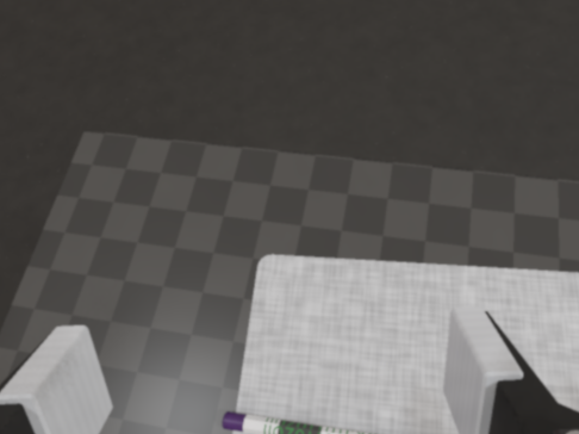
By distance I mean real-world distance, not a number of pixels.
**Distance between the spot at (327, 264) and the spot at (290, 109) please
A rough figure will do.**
That's roughly 116 cm.

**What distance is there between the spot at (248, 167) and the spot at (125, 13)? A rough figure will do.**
Somewhere around 160 cm.

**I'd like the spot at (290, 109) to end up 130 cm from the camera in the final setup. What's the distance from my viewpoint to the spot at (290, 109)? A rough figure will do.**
That's 143 cm.

